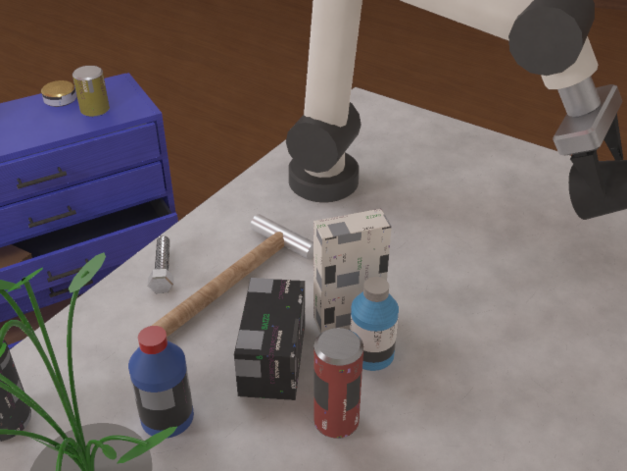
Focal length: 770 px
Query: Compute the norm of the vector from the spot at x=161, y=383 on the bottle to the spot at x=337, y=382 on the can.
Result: Approximately 189mm
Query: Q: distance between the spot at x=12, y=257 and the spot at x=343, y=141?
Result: Approximately 1212mm
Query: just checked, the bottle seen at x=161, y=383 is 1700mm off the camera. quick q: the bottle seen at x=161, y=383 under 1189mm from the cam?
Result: No
